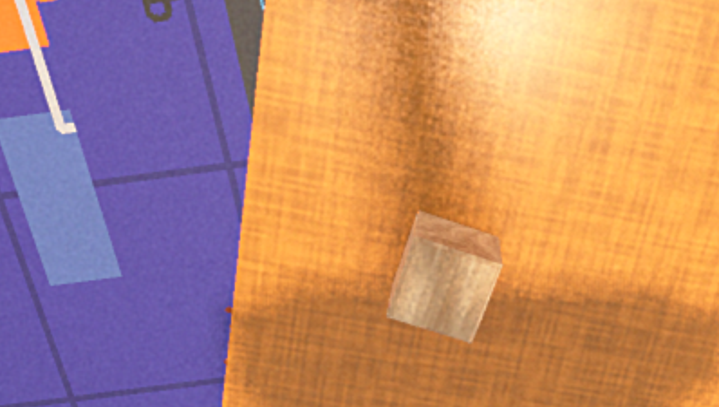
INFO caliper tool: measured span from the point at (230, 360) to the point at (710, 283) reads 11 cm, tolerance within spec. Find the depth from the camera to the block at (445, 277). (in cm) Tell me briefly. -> Depth: 16.1 cm.
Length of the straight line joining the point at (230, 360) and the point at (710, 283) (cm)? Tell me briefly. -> From what you told me, 11 cm.
